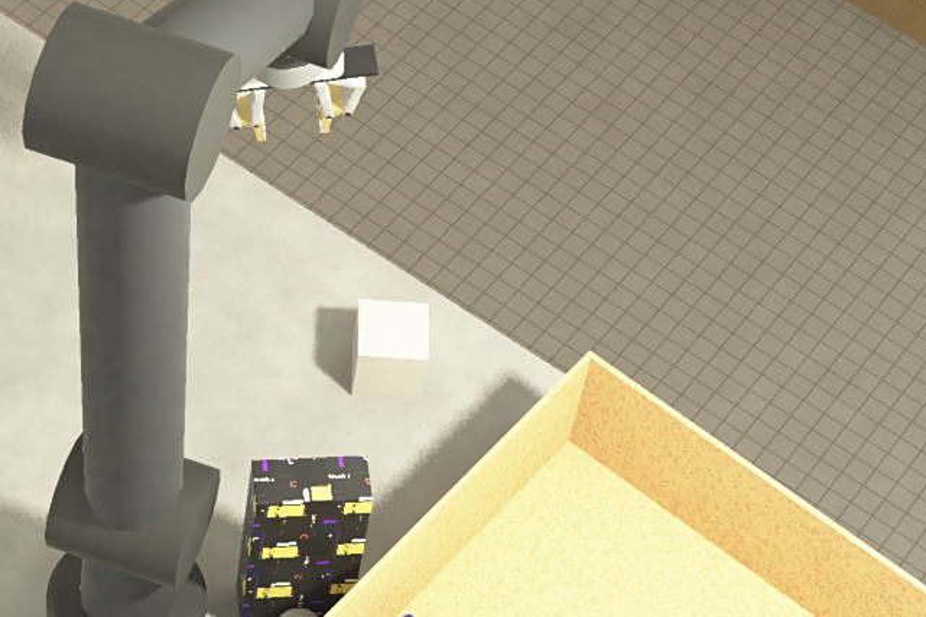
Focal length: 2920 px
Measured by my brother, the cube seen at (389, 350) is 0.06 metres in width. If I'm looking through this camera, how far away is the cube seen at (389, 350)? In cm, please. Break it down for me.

Real size = 6.0 cm (from the question)
Endpoints: (352, 347), (427, 352)
Size in pixels = √((427 − 352)² + (352 − 347)²) = 75 px
Distance = focal length × real size ÷ size in pixels = 2920 × 6.0 ÷ 75 = 233.6 cm
